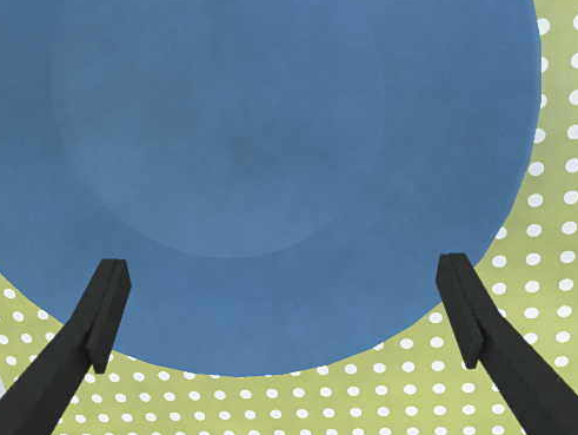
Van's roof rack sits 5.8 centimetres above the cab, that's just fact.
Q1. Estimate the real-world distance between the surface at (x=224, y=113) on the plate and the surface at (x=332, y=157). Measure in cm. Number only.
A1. 4.9

